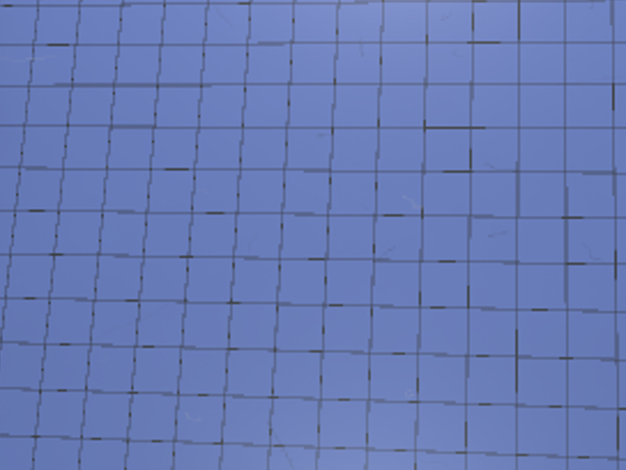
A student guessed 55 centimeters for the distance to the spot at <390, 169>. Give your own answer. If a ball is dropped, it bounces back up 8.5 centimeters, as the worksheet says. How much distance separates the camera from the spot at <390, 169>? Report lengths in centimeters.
About 41.3 centimeters from the camera.
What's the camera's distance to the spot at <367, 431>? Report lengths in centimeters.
Depth: 38.5 centimeters.
